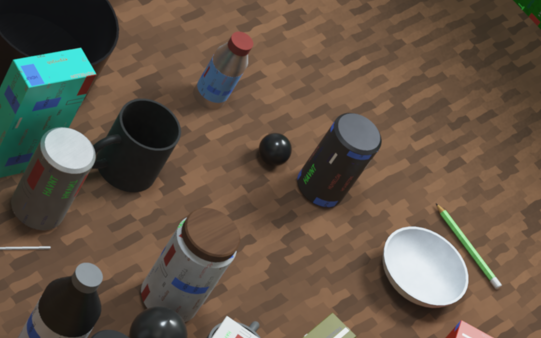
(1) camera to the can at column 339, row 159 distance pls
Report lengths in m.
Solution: 2.33
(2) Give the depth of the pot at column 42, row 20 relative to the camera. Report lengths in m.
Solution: 2.4
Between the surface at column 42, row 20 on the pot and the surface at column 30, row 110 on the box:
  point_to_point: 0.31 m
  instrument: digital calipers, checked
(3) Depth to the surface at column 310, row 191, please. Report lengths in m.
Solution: 2.43
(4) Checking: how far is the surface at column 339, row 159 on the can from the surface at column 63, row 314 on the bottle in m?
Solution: 0.51
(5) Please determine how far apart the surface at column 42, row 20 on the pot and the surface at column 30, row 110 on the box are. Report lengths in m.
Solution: 0.31
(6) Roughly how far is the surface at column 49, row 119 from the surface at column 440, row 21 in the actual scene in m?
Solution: 0.79
